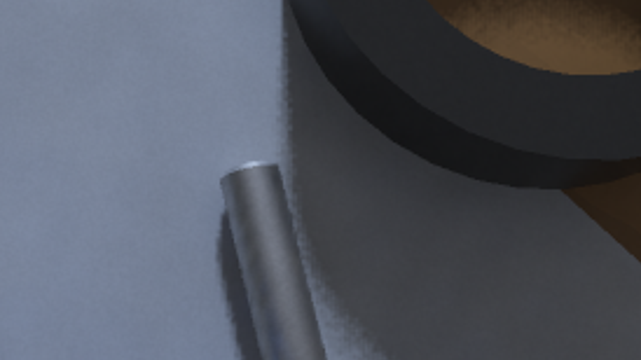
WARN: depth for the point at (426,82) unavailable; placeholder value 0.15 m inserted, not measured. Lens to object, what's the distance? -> 0.189 m
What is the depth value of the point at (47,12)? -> 0.205 m
